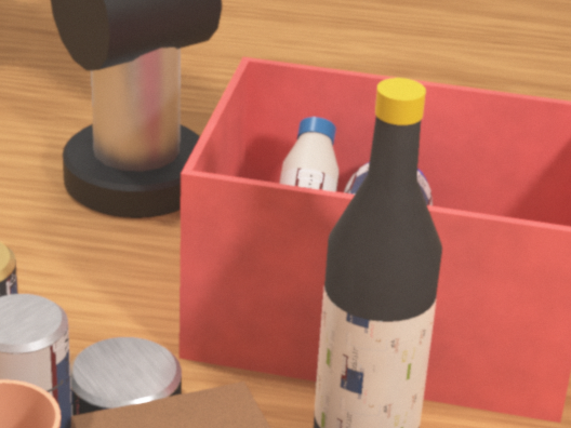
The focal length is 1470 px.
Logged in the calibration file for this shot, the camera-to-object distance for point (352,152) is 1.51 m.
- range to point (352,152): 1.51 m
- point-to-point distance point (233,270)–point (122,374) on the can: 0.14 m
